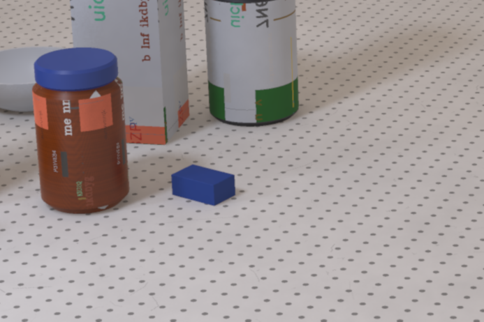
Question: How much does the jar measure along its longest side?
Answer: 11.9 centimeters

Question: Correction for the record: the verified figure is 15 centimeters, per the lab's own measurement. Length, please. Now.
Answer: 15 centimeters

